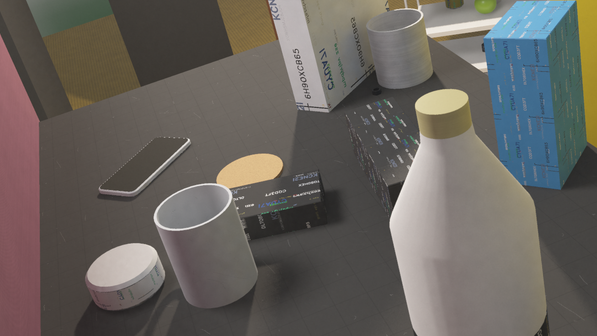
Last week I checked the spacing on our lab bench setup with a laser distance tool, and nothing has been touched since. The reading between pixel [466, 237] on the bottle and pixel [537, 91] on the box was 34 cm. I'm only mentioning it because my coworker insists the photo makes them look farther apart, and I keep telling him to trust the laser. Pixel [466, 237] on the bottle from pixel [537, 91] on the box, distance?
It comes to 34 cm.

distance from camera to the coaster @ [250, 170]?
It's 86.8 cm away.

